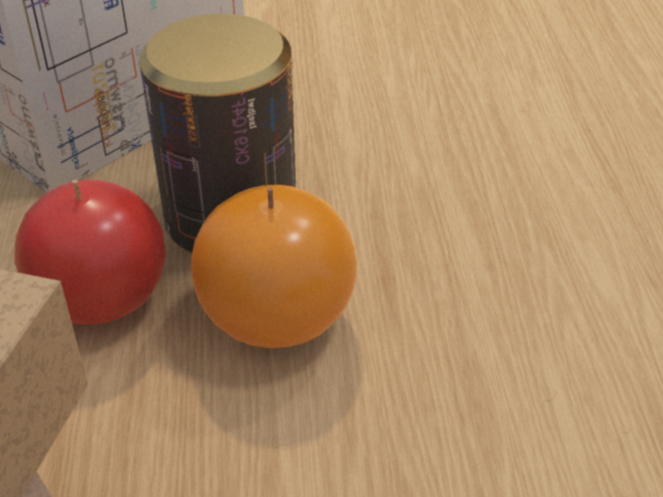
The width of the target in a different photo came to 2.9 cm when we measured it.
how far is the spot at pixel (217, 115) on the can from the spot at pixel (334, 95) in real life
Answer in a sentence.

The distance from the spot at pixel (217, 115) on the can to the spot at pixel (334, 95) is 19.9 cm.

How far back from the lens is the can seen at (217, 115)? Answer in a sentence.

The camera sees the can seen at (217, 115) at a depth of 44.2 cm.

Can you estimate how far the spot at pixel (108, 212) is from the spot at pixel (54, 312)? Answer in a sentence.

The vector from the spot at pixel (54, 312) to the spot at pixel (108, 212) has a length of 11.7 cm.

